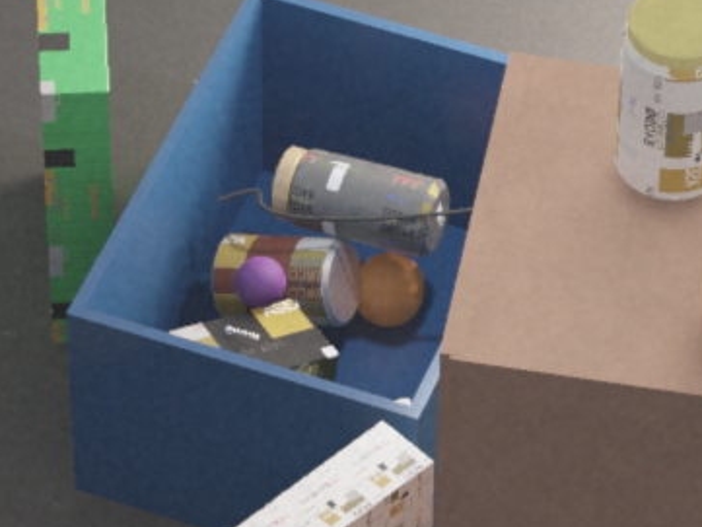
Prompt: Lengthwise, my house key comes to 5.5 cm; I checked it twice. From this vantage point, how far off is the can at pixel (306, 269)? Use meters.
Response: It's about 4.52 m away.

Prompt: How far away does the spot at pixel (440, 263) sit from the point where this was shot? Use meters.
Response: Depth: 4.66 m.

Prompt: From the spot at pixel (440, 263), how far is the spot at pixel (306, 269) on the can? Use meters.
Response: approx 0.18 m

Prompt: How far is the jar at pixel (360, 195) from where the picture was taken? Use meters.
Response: About 4.51 m.

